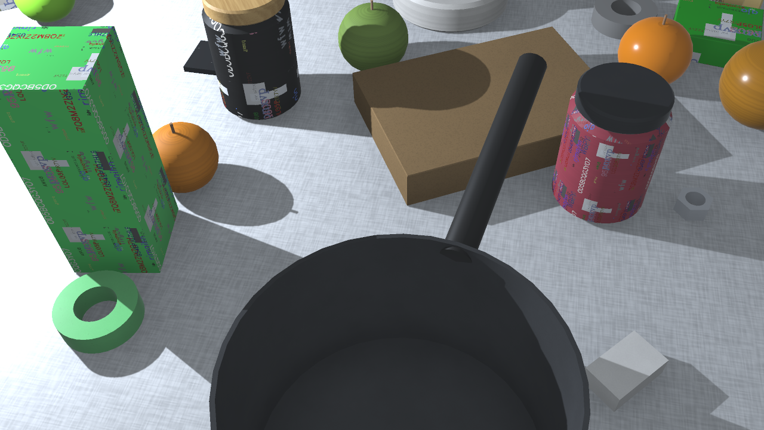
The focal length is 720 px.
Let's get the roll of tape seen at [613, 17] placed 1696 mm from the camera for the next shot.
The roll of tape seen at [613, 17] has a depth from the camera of 768 mm.
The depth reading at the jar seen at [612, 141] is 529 mm.
